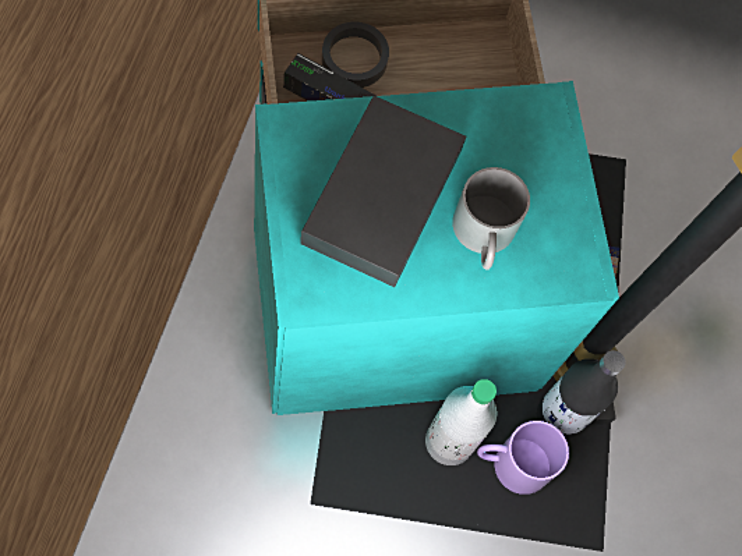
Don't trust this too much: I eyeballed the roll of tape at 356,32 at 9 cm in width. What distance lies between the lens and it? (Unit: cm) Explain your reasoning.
True span: about 9.6 cm
Edge pixels: (326, 36), (385, 65)
Span in pixels = sqrt((385 - 326)^2 + (65 - 36)^2) = 66 px
Focal length: about 1210 px
Depth = focal length * true span / span in pixels = 1210 * 9.6 / 66 = 176.0 cm
